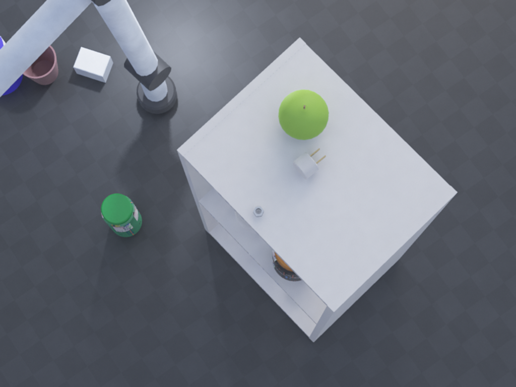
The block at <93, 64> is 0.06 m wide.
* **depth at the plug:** 1.2 m
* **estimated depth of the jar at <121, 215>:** 1.65 m
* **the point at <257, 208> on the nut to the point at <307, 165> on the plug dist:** 0.08 m
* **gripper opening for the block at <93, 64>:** 0.06 m
